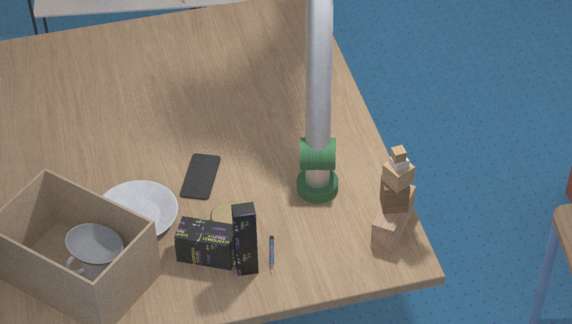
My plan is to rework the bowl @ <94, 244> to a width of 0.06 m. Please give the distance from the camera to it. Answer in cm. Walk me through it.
Physical size ≈ 11.9 cm
Opposite edges: (65, 244), (123, 244)
Apparent size = 123 - 65 = 58 px
Focal length ≈ 1090 px
Depth = focal length × physical size / apparent size = 1090 × 11.9 / 58 = 223.6 cm
